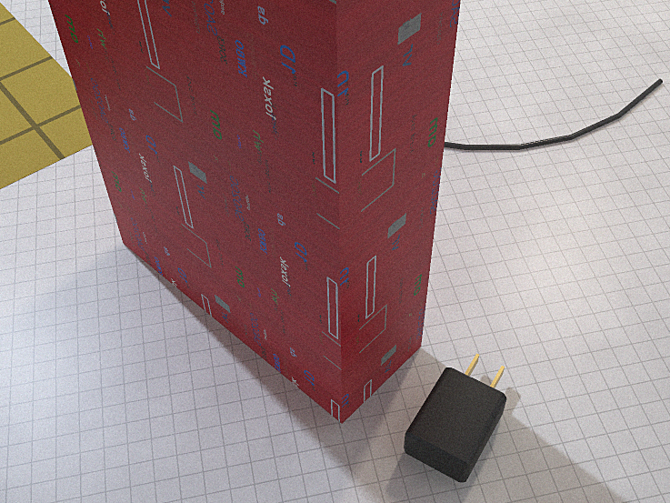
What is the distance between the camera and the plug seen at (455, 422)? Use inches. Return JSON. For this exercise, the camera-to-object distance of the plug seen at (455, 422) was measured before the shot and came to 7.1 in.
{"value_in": 7.1}
